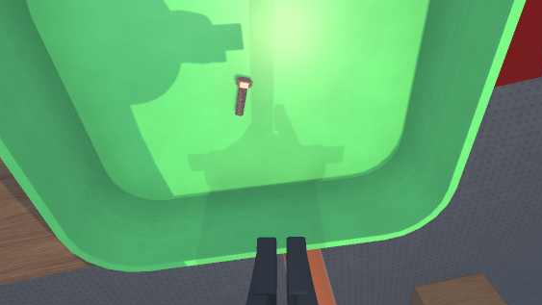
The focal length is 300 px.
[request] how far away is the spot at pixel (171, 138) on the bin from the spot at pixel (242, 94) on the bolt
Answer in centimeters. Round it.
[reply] Approx. 8 centimeters.
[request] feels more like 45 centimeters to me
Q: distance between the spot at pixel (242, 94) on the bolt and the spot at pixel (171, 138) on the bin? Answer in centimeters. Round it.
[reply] Approx. 8 centimeters.
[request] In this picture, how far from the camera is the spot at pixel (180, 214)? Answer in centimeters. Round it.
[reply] Approx. 31 centimeters.
